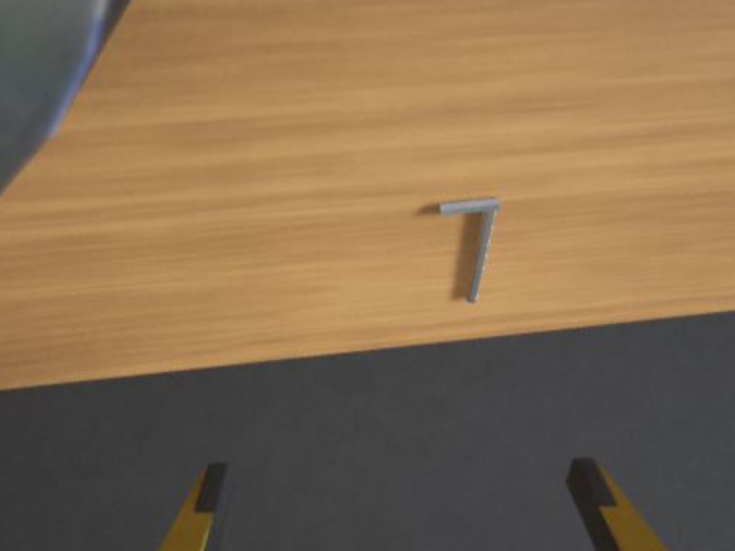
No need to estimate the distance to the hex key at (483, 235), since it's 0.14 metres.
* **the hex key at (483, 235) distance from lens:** 0.14 metres
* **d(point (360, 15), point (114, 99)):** 0.05 metres
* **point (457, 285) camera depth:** 0.16 metres
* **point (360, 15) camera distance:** 0.09 metres
